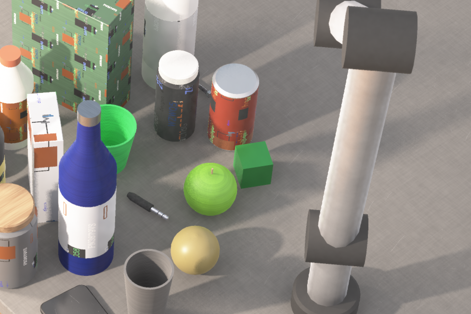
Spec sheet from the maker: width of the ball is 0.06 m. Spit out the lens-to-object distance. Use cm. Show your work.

Real size = 6.0 cm (your figure)
Edges: (171, 250), (219, 250)
Size in pixels = 219 - 171 = 48 px
Focal length ≈ 1970 px
Depth = focal length * real size / size in pixels = 1970 * 6.0 / 48 = 246.2 cm
